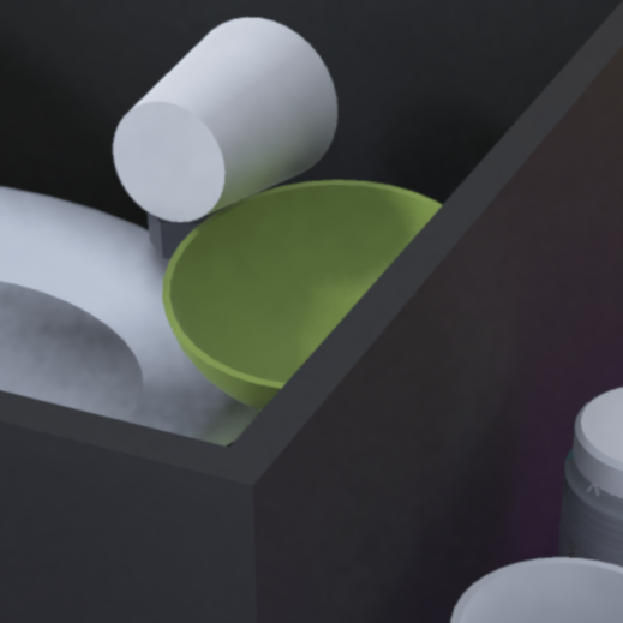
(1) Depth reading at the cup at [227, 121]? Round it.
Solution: 77 cm
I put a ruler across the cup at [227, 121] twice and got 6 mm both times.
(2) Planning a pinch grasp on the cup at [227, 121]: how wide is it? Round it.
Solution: That 6 mm doesn't fit this picture. I'd estimate 6 cm.
